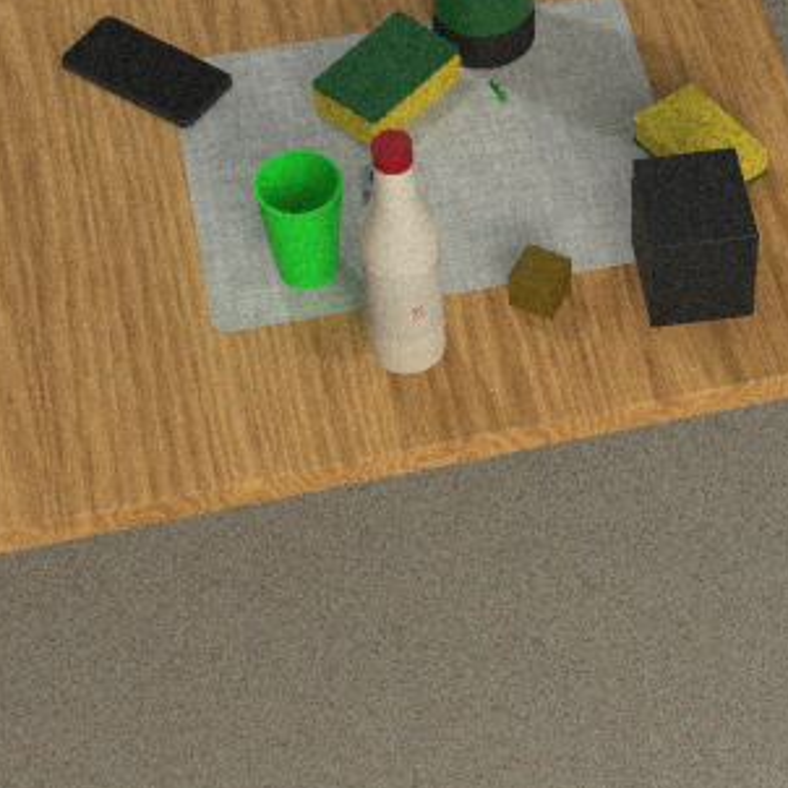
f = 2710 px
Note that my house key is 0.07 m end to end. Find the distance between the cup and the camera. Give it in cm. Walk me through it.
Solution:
True span ~ 11.1 cm
Edge pixels: (297, 150), (297, 288)
Span in pixels = 288 - 150 = 138 px
Distance = focal length * true span / span in pixels = 2710 * 11.1 / 138 = 218.0 cm
